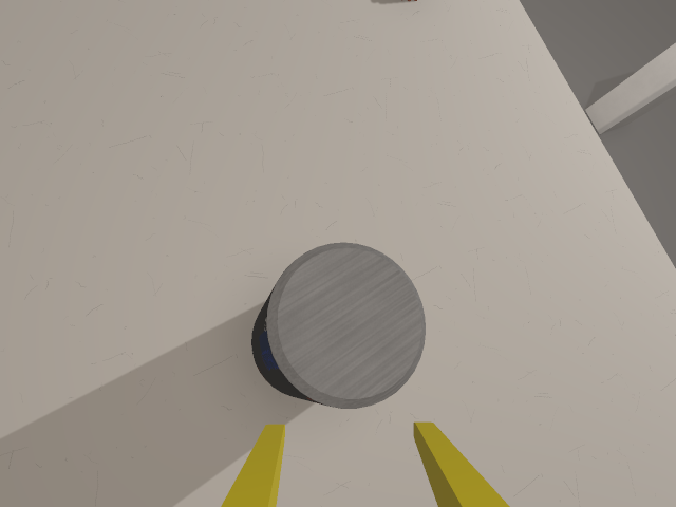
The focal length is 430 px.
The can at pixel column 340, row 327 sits 18.5 centimeters from the camera.
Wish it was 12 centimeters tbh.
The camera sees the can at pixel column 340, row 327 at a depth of 18.5 centimeters.
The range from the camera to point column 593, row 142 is 41.1 centimeters.
